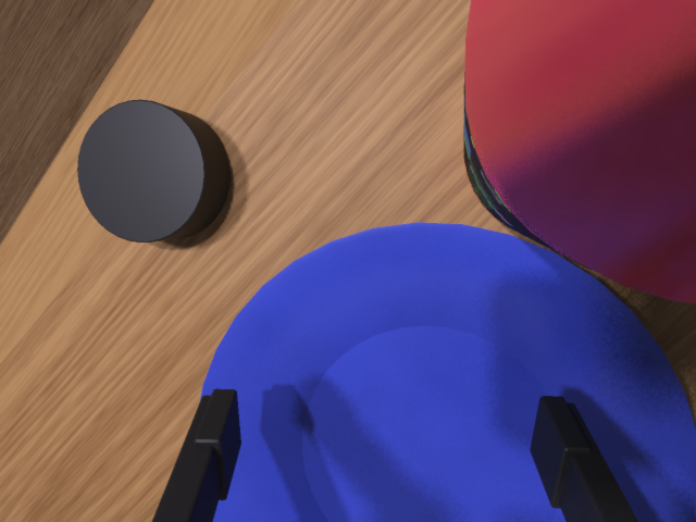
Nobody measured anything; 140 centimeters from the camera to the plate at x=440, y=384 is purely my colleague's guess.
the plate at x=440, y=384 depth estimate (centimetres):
18.9
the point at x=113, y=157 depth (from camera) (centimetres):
18.6
